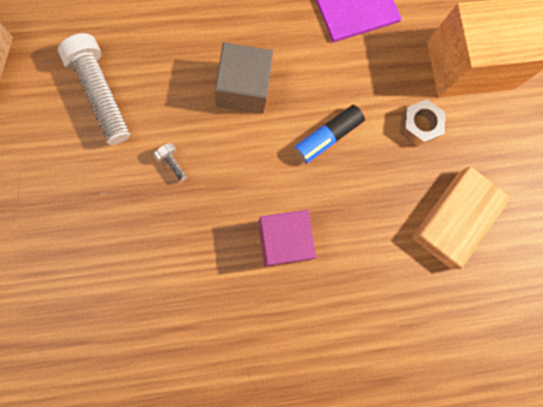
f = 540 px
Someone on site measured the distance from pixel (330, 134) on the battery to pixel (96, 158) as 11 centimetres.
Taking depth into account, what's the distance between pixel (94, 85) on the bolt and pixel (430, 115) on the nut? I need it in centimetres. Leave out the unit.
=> 16
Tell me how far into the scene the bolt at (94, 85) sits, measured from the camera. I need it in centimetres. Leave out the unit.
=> 24.2
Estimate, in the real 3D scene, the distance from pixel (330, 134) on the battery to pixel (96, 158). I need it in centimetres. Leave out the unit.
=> 11
